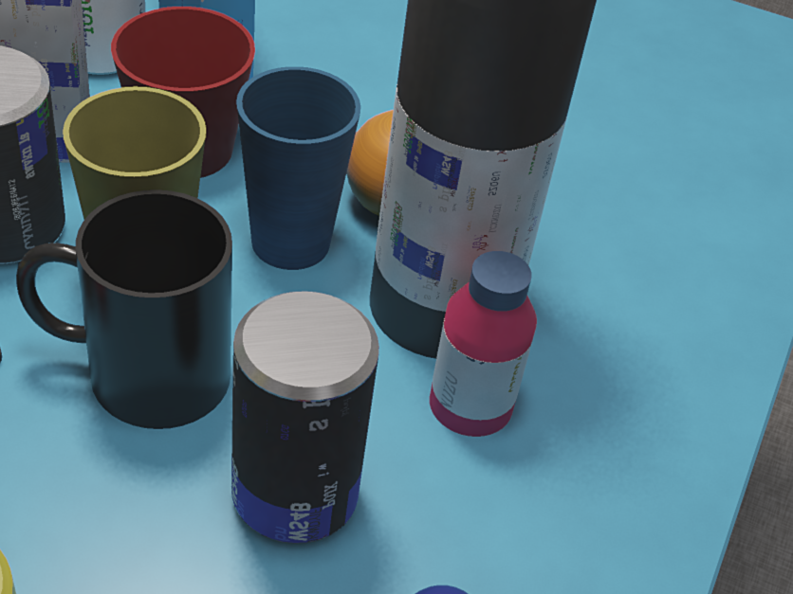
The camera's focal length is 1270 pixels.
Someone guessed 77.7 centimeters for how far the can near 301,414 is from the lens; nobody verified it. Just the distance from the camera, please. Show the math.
Real span ≈ 6.3 cm
Edges: (232, 415), (369, 419)
Span in the image = √((369 − 232)² + (419 − 415)²) = 137 px
Depth = focal length × real span / span in the image = 1270 × 6.3 / 137 = 58.4 cm
